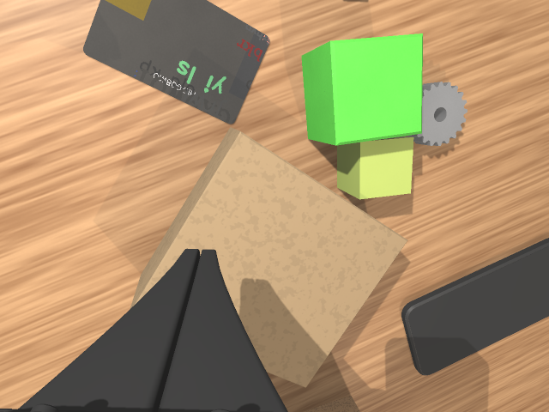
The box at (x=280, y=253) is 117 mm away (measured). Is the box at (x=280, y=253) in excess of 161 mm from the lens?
no
